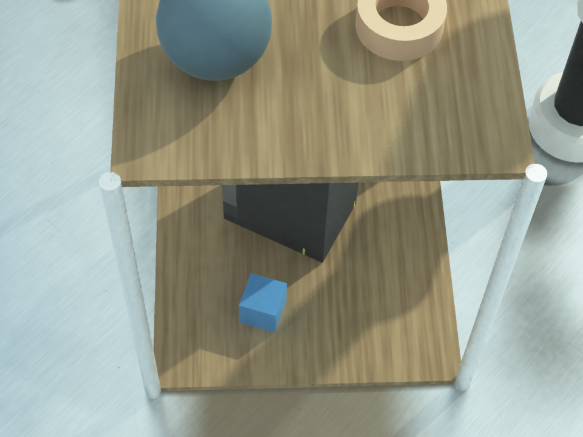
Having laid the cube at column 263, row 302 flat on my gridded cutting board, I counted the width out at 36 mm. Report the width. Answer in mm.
36 millimeters
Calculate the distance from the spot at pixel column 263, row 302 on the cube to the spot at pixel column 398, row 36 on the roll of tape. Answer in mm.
319 millimeters
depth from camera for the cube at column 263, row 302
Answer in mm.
1005 millimeters
